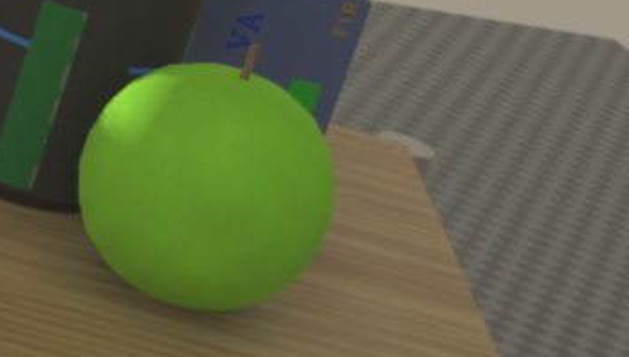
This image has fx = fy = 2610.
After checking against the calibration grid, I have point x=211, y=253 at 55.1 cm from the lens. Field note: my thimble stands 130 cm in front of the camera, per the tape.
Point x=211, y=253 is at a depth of 55.1 cm.
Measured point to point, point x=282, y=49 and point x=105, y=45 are 9.5 cm apart.
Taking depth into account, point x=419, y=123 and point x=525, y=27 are 97.8 cm apart.
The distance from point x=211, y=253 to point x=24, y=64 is 6.9 cm.
